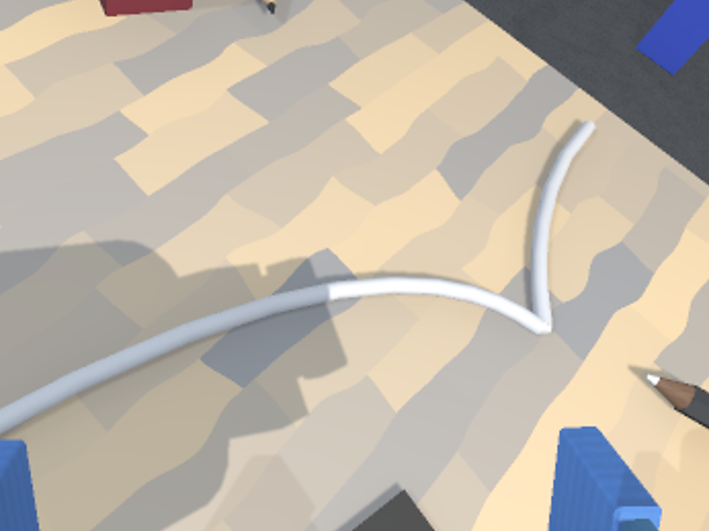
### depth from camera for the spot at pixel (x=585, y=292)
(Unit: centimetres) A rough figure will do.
23 cm.

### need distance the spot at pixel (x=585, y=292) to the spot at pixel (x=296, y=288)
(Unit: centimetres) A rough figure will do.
10 cm.

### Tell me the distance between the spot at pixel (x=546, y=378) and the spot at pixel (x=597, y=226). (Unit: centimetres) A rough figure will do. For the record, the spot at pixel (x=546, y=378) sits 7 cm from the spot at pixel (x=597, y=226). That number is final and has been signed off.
7 cm.

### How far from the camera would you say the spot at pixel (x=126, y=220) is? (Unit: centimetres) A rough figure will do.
19 cm.

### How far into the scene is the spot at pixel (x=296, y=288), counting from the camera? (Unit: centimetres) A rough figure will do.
20 cm.

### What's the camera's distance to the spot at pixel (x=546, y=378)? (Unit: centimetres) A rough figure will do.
21 cm.

